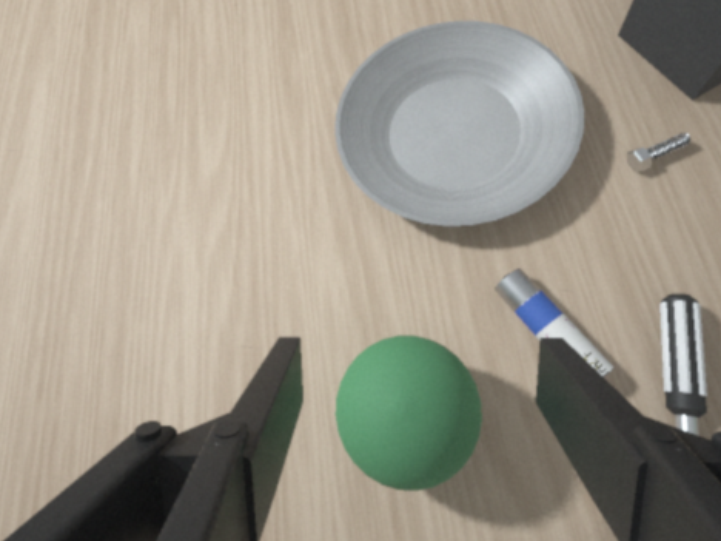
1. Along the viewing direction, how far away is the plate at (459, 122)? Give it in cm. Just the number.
29.3
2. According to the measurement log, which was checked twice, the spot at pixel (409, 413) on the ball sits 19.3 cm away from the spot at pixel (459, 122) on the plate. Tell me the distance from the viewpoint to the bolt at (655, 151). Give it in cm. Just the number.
26.1
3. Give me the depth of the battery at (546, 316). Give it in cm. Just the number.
23.6
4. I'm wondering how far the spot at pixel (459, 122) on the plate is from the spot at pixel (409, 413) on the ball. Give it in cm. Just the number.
19.3
